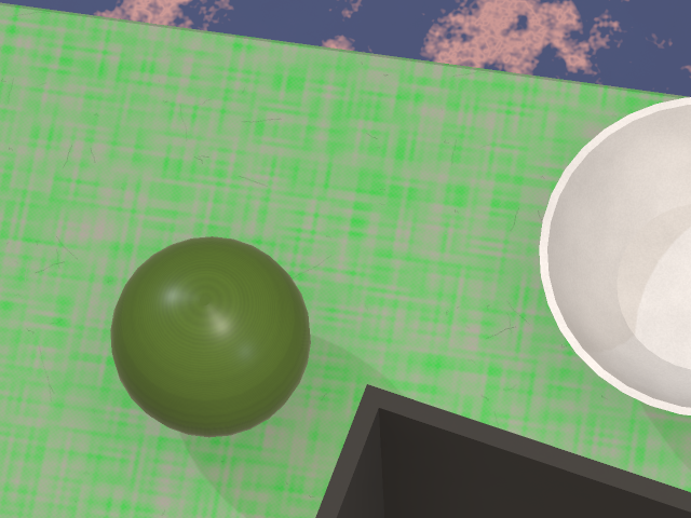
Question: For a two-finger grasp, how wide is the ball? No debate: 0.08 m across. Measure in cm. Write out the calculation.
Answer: True size ~ 8.0 cm (given)
No estimate is needed, so the answer is 8.0 cm.
